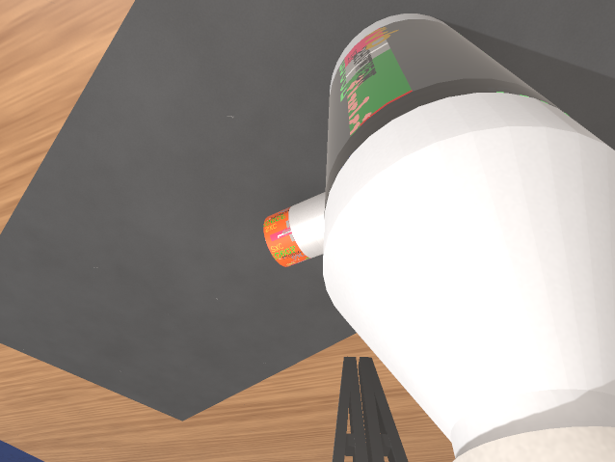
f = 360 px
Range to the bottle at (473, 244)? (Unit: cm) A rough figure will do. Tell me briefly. The camera depth at the bottle at (473, 244) is 6 cm.
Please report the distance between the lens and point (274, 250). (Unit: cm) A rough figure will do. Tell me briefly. The camera is separated from point (274, 250) by 20 cm.
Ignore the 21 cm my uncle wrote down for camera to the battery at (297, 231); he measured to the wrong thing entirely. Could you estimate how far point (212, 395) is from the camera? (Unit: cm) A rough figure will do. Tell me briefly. Along the camera's viewing axis, point (212, 395) is 38 cm out.
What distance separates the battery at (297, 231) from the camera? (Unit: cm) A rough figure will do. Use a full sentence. The battery at (297, 231) has a depth from the camera of 20 cm.
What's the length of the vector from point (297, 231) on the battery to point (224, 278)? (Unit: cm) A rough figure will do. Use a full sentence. The Euclidean distance from point (297, 231) on the battery to point (224, 278) measures 10 cm.
